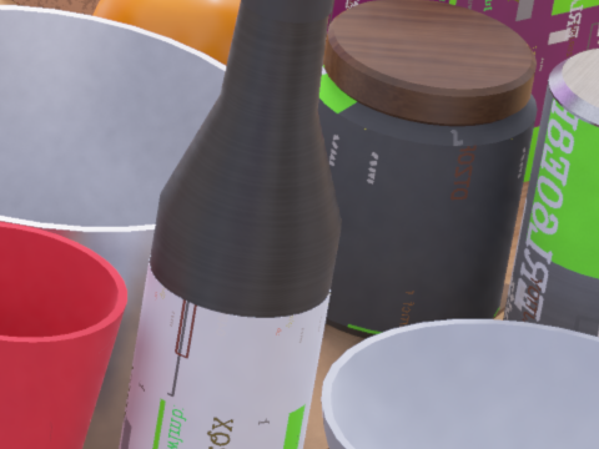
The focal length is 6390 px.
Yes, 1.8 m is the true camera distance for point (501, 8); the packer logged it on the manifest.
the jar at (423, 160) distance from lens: 1.71 m
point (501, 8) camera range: 1.8 m
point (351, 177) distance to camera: 1.72 m
